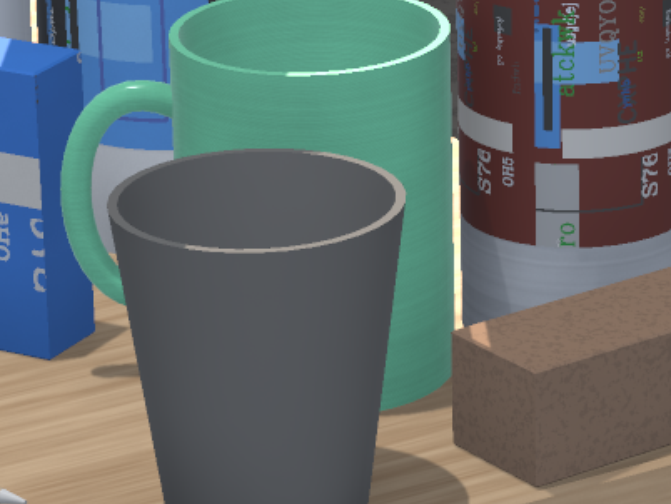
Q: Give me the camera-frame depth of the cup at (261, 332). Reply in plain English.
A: The camera is separated from the cup at (261, 332) by 1.26 m.
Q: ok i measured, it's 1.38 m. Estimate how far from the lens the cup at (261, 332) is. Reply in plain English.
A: Along the camera's viewing axis, the cup at (261, 332) is 1.38 m out.
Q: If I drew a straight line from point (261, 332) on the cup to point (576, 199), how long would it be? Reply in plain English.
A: From point (261, 332) on the cup to point (576, 199) it is 0.19 m.
